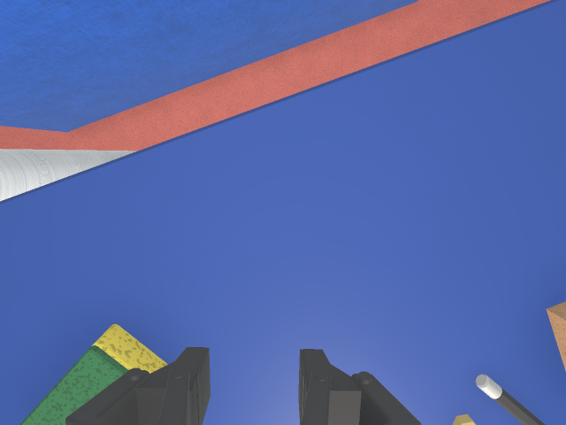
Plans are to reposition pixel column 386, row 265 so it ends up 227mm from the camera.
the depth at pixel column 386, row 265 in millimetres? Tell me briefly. Somewhere near 206mm.
